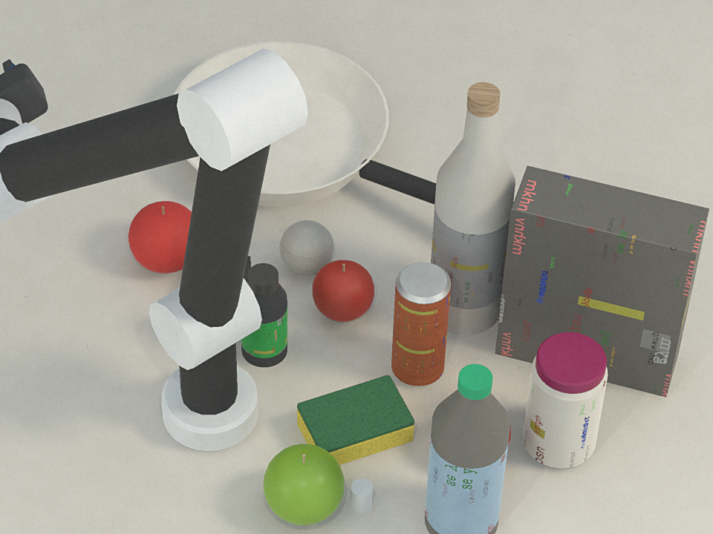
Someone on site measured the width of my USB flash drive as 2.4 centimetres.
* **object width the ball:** 6 centimetres
